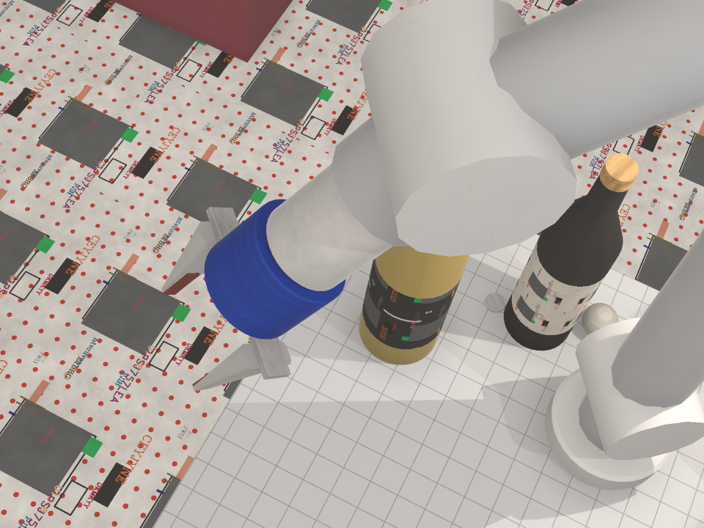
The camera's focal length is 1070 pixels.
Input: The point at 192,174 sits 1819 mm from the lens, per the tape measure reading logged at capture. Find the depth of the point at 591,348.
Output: Approx. 825 mm
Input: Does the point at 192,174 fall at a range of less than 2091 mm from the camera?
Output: Yes
